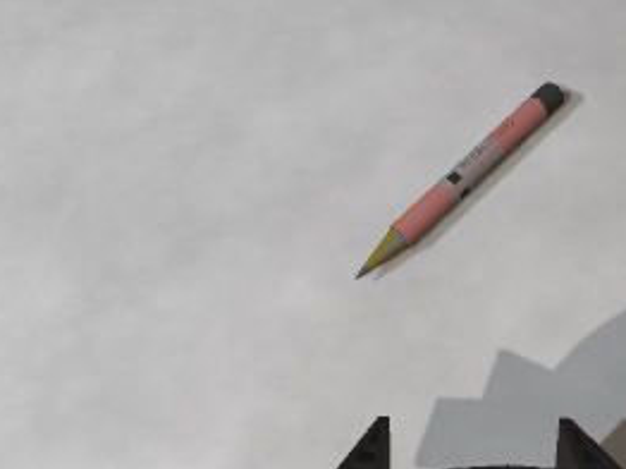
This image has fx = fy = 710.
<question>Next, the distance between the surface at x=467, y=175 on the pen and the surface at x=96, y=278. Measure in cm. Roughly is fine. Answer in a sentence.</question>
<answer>From the surface at x=467, y=175 on the pen to the surface at x=96, y=278 it is 15cm.</answer>
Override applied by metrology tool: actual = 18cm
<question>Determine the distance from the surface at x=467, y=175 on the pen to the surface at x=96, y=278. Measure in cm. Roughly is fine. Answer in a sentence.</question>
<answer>As the crow flies, the surface at x=467, y=175 on the pen to the surface at x=96, y=278 is 18cm.</answer>
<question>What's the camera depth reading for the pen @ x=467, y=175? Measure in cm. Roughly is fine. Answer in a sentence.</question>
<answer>Relative to the camera, the pen @ x=467, y=175 sits at a depth of 31cm.</answer>
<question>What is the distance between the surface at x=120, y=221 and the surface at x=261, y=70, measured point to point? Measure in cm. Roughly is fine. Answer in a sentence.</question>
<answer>The direct distance between the surface at x=120, y=221 and the surface at x=261, y=70 works out to 11cm.</answer>
